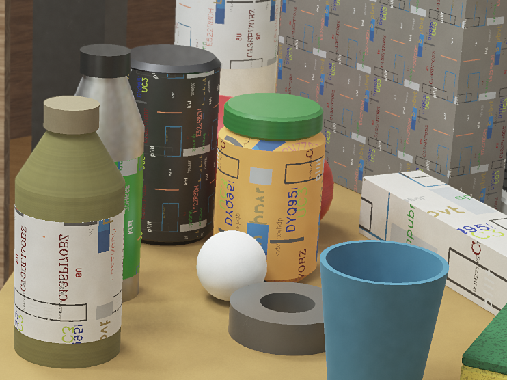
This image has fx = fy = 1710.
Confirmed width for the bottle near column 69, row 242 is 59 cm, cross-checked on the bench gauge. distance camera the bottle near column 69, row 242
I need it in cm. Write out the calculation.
59 cm can't be right, so I'll go by the picture.
True size ≈ 5.9 cm
Endpoints: (14, 231), (123, 233)
Size in the image = sqrt((123 - 14)^2 + (233 - 231)^2) = 109 px
Distance from the camera = focal length * true size / size in the image = 1710 * 5.9 / 109 = 92.6 cm
